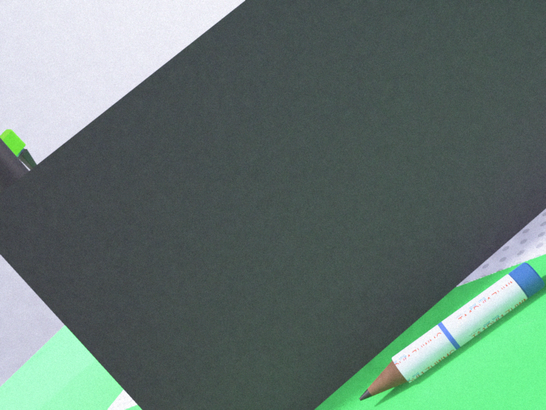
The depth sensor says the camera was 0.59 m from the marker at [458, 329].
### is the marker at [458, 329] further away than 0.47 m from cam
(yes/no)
yes

